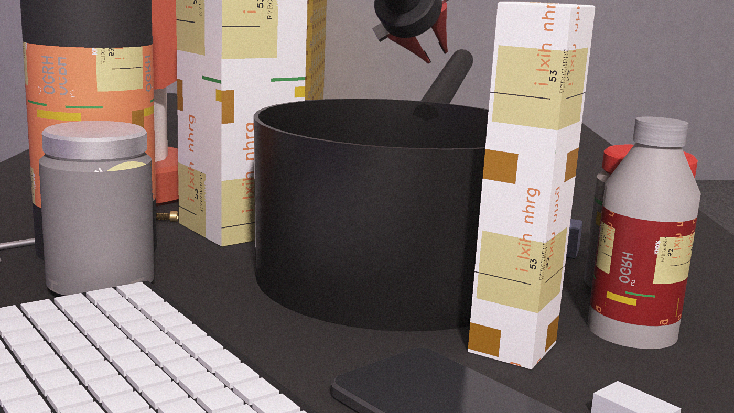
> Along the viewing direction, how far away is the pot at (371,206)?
49.1 cm
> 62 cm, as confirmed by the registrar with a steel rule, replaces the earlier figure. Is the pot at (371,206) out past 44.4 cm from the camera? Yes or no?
yes
